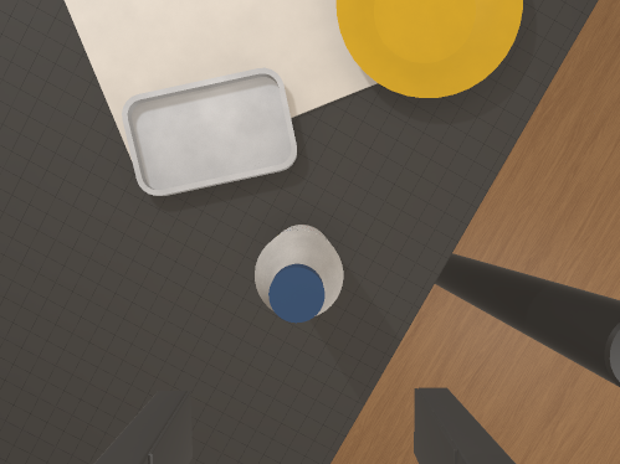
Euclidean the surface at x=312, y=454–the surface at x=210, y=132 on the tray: 0.367m
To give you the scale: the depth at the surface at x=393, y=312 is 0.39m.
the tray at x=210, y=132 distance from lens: 0.372m
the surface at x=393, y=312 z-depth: 0.39m
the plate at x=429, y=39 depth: 0.368m
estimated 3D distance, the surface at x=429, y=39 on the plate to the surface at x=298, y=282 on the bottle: 0.312m
